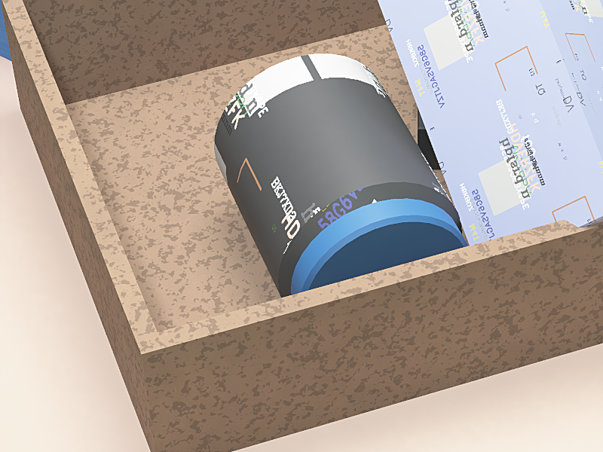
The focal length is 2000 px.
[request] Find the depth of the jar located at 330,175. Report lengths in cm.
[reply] 86 cm.
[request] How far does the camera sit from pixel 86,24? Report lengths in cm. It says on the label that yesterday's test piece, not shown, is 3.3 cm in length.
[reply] 101 cm.
